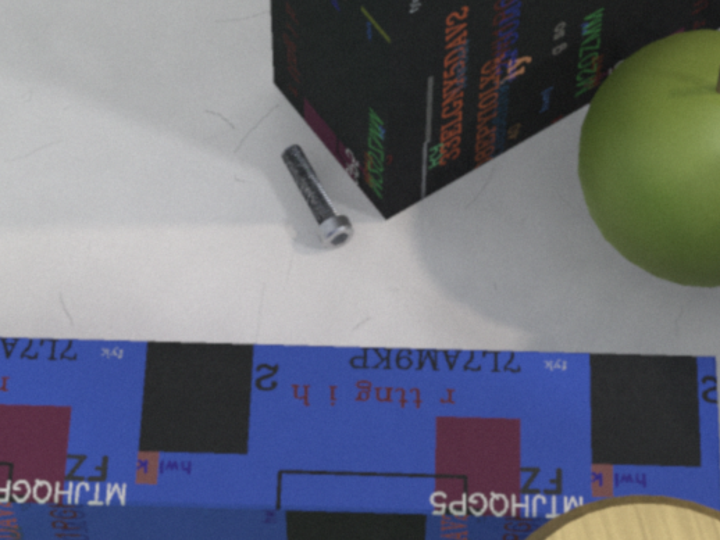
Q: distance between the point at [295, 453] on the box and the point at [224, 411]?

0.02 meters

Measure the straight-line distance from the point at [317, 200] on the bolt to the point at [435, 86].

0.052 meters

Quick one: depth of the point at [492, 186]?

0.729 meters

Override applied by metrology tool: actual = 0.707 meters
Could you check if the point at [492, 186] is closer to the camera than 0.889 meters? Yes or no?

Yes

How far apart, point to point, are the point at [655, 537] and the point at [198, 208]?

0.215 meters

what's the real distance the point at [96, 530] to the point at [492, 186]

0.146 meters

